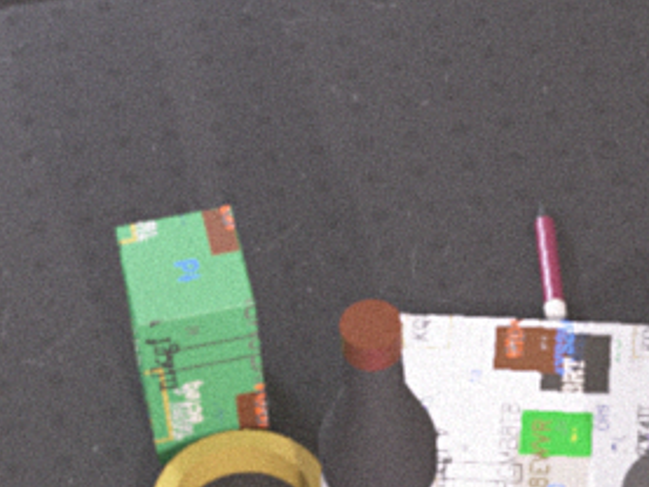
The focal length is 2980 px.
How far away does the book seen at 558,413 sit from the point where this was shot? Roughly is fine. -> 165 cm
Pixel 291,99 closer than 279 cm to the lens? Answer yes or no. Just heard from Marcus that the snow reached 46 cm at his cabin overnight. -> yes
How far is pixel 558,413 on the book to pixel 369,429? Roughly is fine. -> 22 cm
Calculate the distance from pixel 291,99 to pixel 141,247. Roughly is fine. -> 26 cm
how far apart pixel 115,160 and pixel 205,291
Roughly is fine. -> 25 cm
